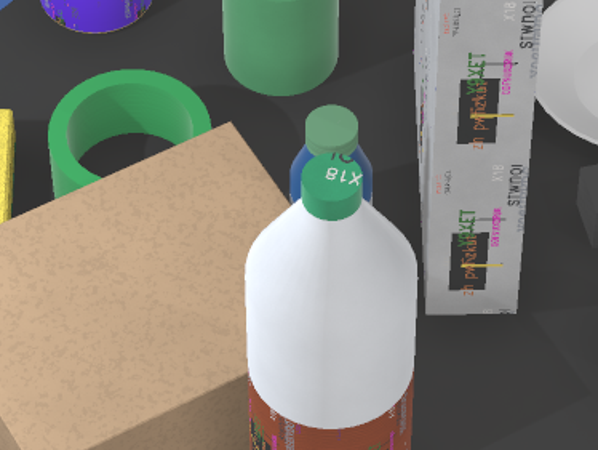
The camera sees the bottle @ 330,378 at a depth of 1.61 m.
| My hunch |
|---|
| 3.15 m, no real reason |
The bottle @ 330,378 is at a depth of 1.61 m.
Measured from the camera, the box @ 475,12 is 1.66 m away.
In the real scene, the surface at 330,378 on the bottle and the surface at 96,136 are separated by 0.4 m, point to point.
